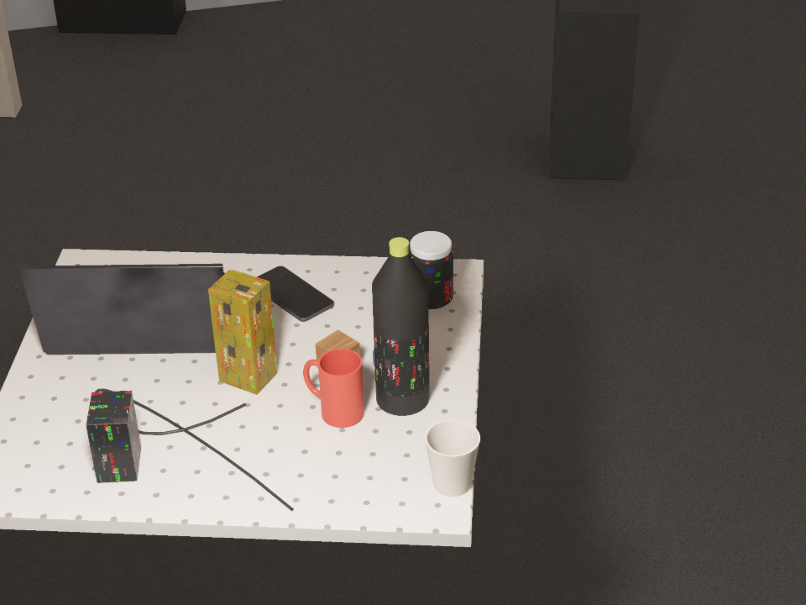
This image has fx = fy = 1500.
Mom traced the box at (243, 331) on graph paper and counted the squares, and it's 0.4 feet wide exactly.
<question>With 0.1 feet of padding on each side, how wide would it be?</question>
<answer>0.6 feet</answer>
